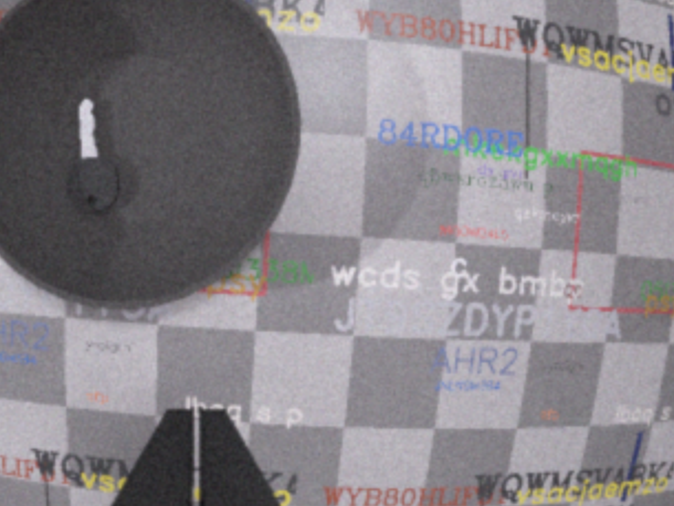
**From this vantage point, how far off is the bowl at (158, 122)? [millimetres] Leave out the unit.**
232

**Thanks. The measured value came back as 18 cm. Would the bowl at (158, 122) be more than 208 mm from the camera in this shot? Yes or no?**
no

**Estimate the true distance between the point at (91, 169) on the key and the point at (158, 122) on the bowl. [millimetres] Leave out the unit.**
26

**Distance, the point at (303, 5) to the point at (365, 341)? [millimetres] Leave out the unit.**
114

